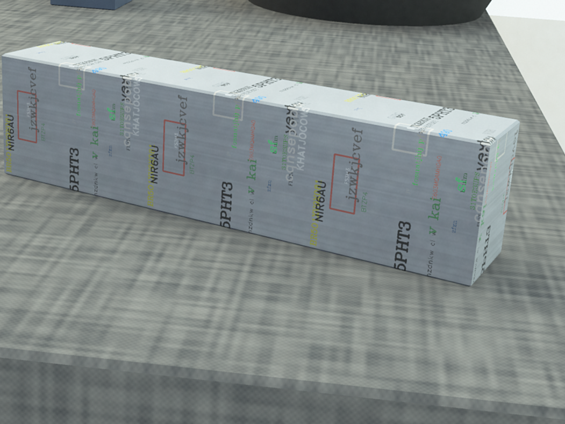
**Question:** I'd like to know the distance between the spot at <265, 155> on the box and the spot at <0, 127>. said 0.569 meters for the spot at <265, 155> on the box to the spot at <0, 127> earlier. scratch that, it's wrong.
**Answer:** They're about 0.17 meters apart.

